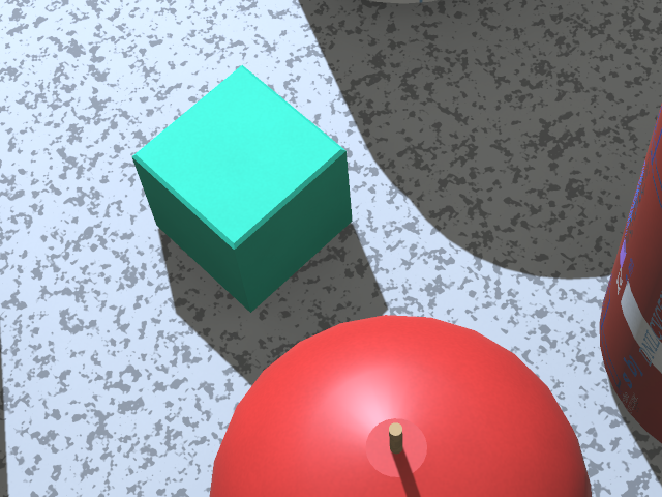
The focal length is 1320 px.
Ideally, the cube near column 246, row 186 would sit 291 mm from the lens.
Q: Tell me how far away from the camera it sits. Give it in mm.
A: 322
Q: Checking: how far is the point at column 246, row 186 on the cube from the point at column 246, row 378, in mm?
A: 51
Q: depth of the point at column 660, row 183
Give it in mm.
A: 253
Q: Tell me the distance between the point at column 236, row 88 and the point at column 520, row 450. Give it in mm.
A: 128
